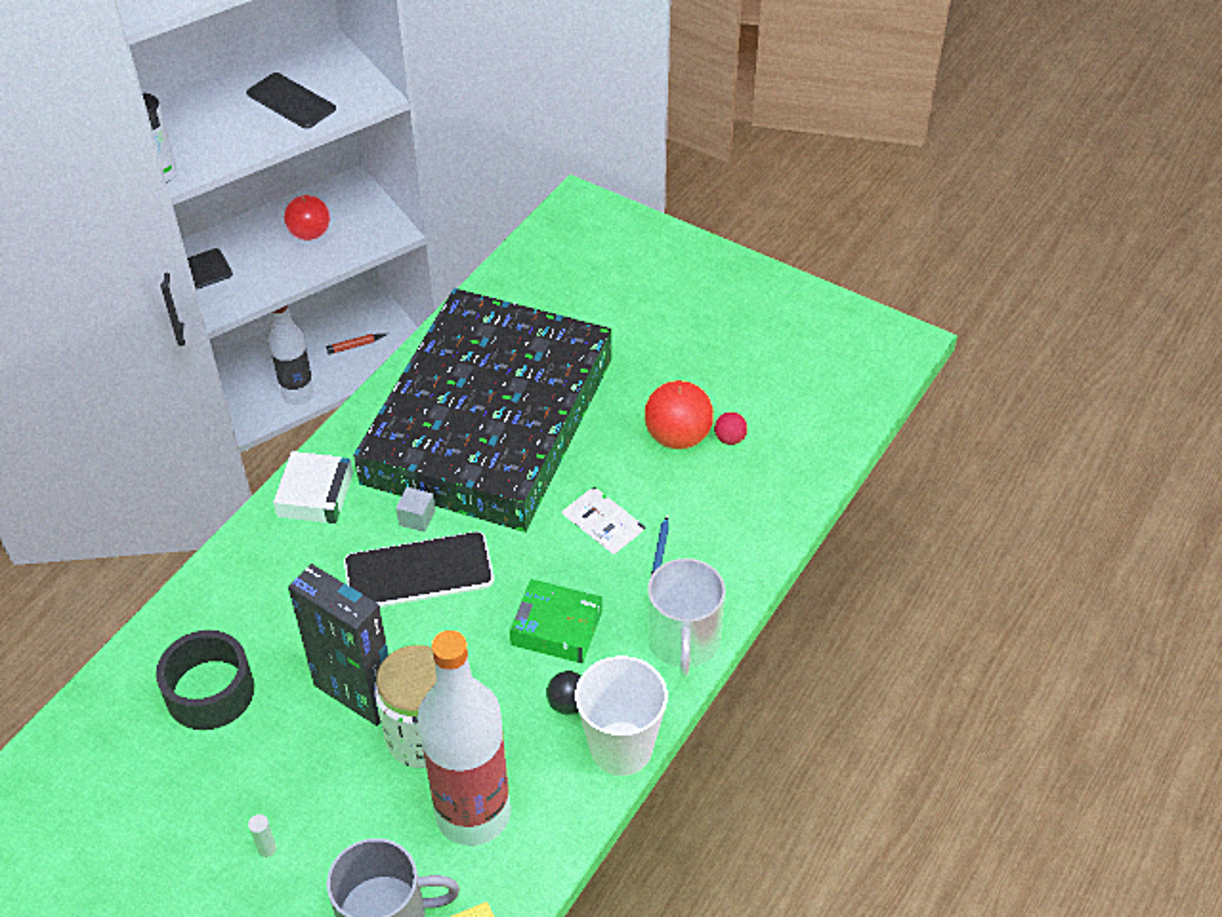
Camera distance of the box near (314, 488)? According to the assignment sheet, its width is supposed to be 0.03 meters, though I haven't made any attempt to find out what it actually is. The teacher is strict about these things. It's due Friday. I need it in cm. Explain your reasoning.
True size ≈ 7.6 cm
Endpoints: (282, 483), (346, 491)
Size in the image = √((346 − 282)² + (491 − 483)²) = 64 px
Focal length ≈ 1650 px
Depth = focal length × true size ÷ size in the image = 1650 × 7.6 ÷ 64 = 195.9 cm
